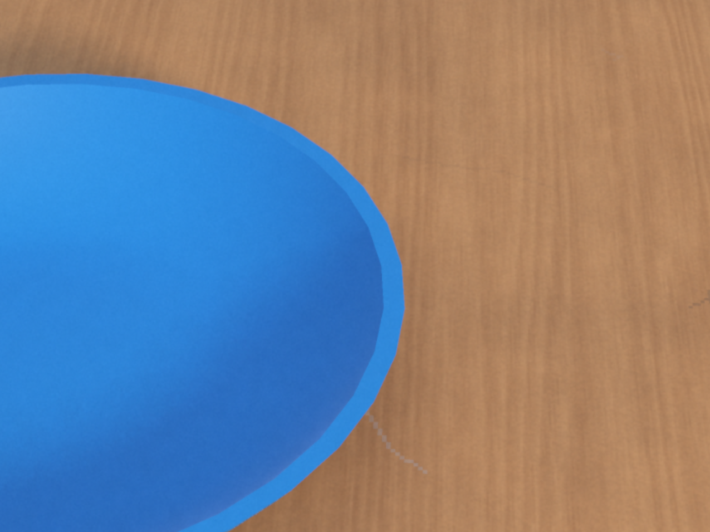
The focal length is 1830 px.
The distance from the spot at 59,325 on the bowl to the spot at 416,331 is 56 mm.
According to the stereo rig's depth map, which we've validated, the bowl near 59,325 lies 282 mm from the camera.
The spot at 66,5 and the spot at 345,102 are 64 mm apart.
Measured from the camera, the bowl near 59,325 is 282 mm away.
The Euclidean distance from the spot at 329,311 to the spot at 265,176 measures 31 mm.
